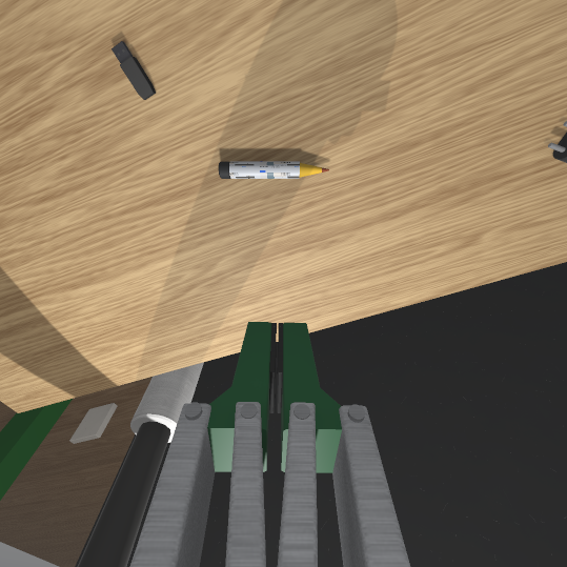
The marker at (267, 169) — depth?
approximately 29.3 cm
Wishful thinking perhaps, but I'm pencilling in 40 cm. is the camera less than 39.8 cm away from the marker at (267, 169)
yes
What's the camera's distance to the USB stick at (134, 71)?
approximately 25.7 cm
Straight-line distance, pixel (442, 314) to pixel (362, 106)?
approximately 60.4 cm
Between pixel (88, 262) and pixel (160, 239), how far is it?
approximately 10.3 cm
